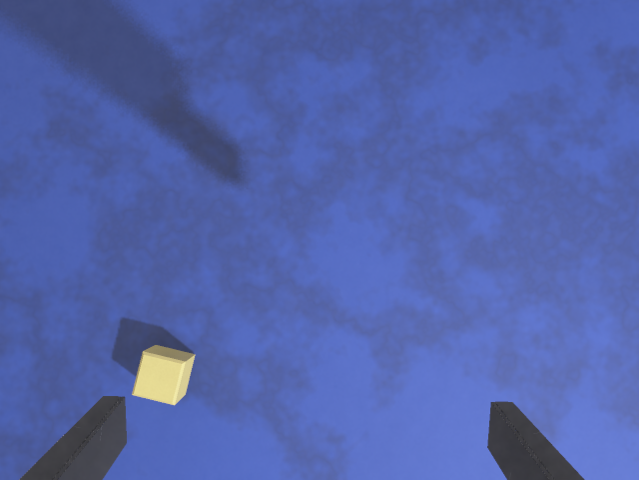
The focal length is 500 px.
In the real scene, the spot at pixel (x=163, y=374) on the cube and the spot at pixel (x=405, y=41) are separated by 0.206 meters, point to point.
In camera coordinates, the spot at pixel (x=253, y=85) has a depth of 0.258 meters.
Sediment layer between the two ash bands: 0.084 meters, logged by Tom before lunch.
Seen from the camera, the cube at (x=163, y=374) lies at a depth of 0.23 meters.
